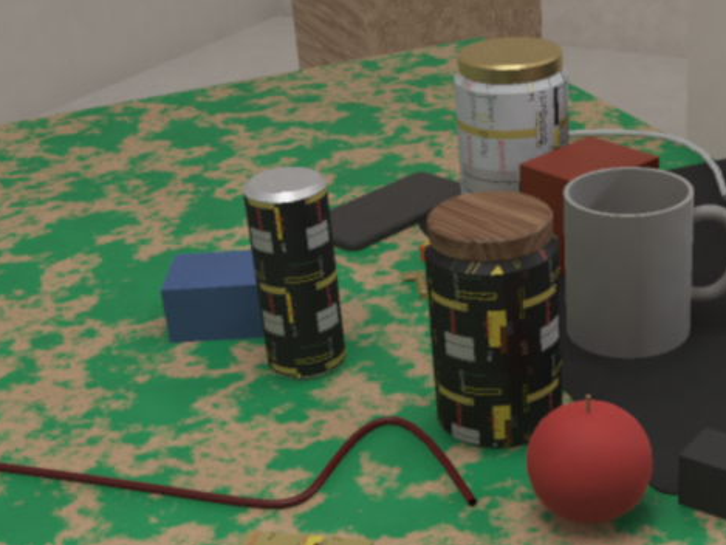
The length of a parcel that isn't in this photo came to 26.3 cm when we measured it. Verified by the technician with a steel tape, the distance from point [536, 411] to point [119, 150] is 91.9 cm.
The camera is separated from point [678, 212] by 111.7 cm.
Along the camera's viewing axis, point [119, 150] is 178.9 cm out.
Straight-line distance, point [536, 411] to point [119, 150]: 91.9 cm.
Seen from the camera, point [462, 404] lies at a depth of 104.2 cm.
